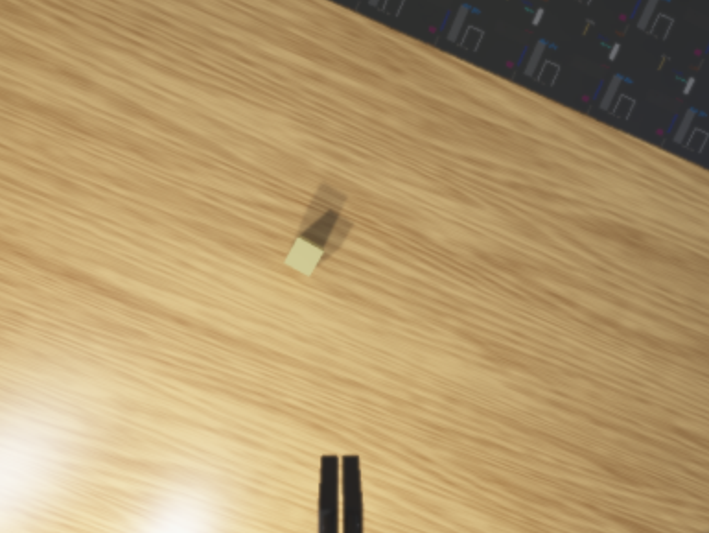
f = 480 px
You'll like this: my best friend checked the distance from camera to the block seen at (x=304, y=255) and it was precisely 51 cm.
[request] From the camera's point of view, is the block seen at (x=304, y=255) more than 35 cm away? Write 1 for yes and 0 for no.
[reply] 1
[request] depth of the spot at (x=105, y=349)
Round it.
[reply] 55 cm
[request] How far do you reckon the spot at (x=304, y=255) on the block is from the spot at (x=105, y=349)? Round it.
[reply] 26 cm
